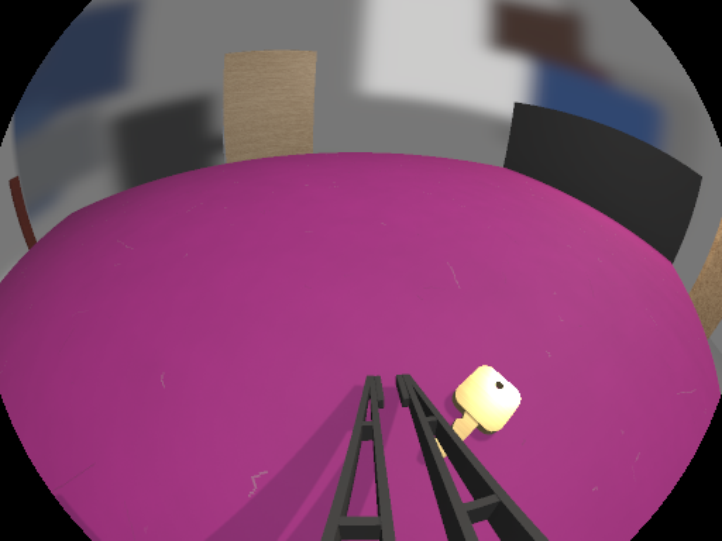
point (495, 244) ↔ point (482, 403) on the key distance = 16.1 centimeters
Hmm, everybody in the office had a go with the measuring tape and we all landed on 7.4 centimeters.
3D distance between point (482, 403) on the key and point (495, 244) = 7.4 centimeters
